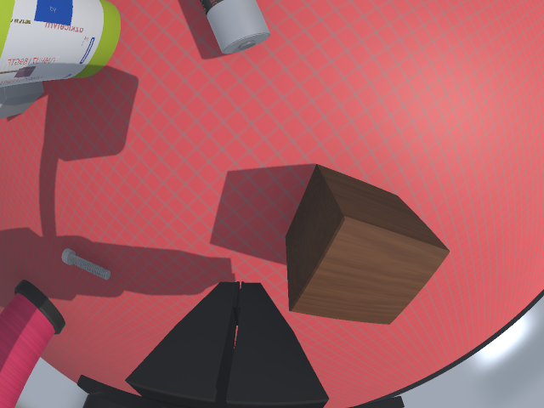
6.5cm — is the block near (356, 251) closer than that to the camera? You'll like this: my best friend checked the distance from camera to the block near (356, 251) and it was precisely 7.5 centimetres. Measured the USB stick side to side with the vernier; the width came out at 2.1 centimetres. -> No
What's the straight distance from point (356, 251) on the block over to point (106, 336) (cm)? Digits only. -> 31.5
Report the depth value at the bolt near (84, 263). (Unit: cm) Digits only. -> 14.9
